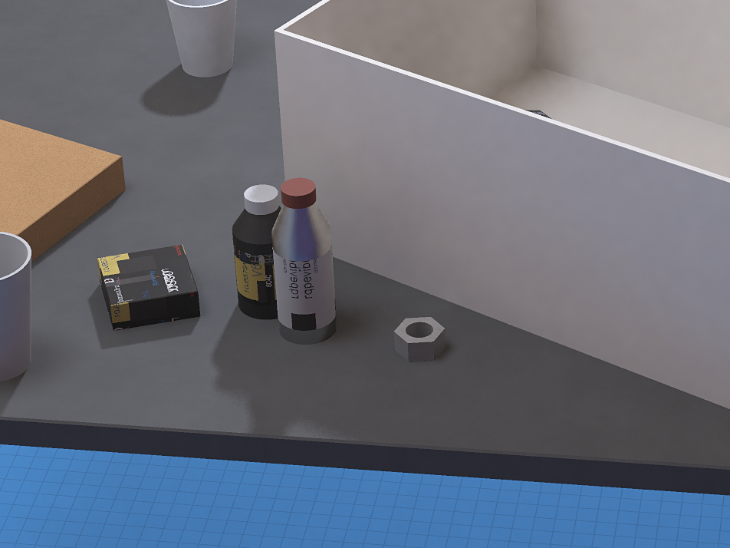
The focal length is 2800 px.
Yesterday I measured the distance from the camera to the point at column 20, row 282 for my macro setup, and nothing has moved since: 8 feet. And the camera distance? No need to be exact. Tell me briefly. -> It's 8 feet away.
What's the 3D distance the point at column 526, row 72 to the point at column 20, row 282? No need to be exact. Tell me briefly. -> Straight line: 2 feet.
